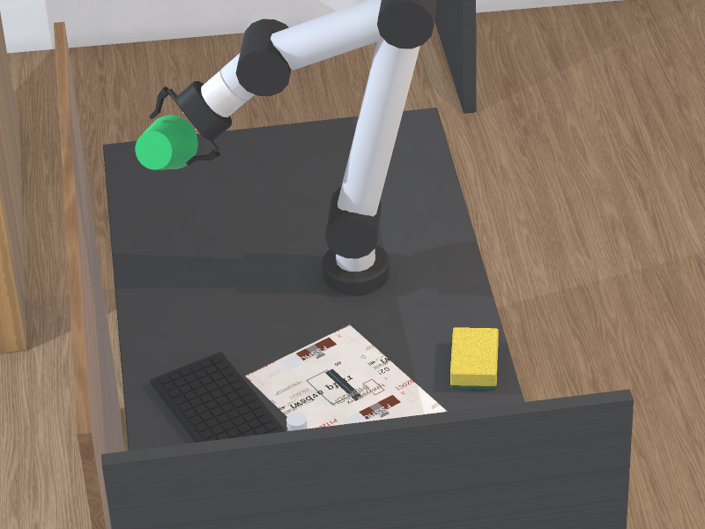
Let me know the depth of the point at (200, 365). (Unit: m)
Depth: 3.56 meters.
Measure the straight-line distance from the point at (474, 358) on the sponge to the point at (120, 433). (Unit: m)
~1.06 meters
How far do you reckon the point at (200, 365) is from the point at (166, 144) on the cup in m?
Estimated: 0.37 meters.
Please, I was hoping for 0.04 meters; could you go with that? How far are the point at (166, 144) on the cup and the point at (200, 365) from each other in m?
Just about 0.37 meters.
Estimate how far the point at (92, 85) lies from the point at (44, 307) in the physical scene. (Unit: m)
Close to 0.86 meters.
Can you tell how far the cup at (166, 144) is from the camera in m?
It's roughly 3.56 meters from the lens.
